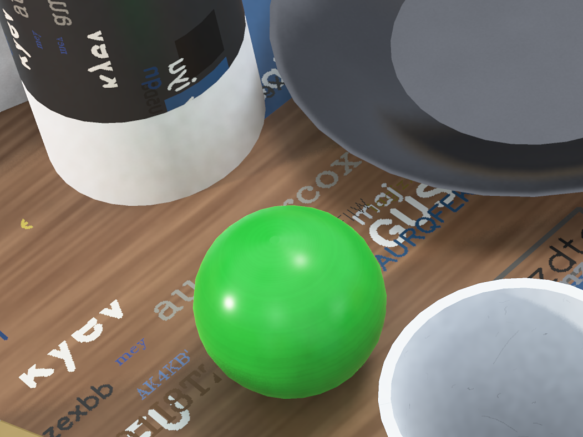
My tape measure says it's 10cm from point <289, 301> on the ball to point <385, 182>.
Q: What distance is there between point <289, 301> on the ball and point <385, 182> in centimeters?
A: 10cm, going by the figure you gave.
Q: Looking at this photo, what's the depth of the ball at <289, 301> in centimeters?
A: 57cm from the camera.
